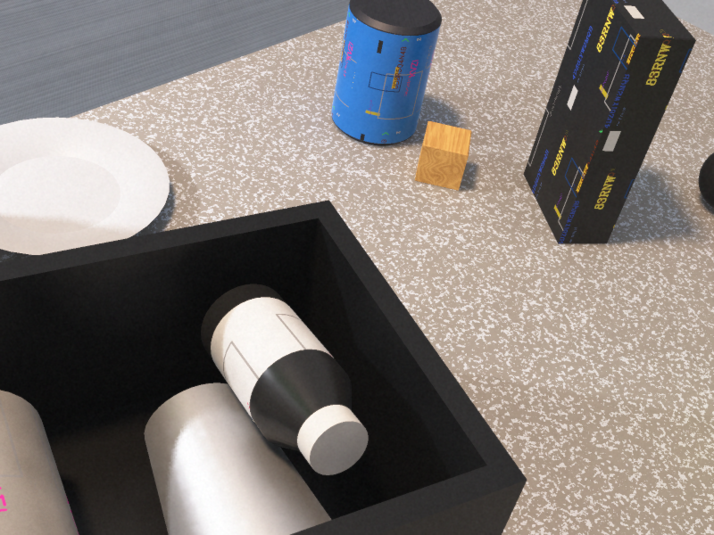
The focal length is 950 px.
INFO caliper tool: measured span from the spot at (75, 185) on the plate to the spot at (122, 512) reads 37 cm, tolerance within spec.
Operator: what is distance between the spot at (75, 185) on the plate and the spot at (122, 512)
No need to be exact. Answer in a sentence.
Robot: In the real scene, the spot at (75, 185) on the plate and the spot at (122, 512) are separated by 37 cm, point to point.
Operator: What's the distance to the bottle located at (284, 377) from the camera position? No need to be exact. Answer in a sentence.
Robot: The distance from the camera to the bottle located at (284, 377) is 59 cm.
